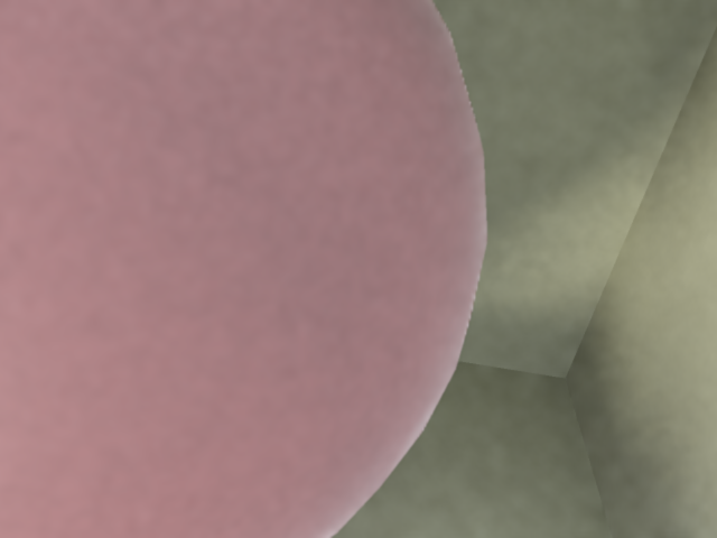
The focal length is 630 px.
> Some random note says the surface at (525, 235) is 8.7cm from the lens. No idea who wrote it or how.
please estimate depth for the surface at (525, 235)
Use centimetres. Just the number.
9.1
